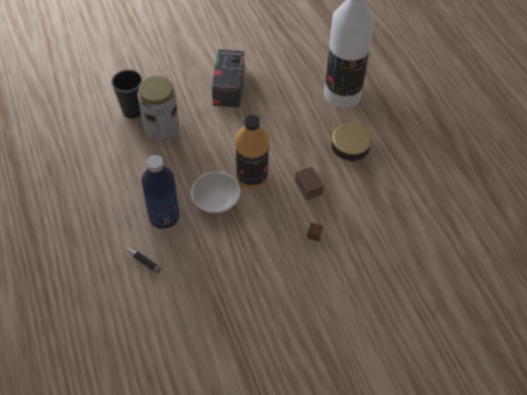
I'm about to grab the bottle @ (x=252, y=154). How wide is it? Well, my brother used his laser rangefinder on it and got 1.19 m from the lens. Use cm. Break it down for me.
Depth = 119.0 cm (as stated)
Endpoints: (236, 151), (268, 151)
Size in the image = 268 - 236 = 32 px
Focal length ~ 730 px
True size = depth * size in the image / focal length = 119.0 * 32 / 730 = 5.2 cm
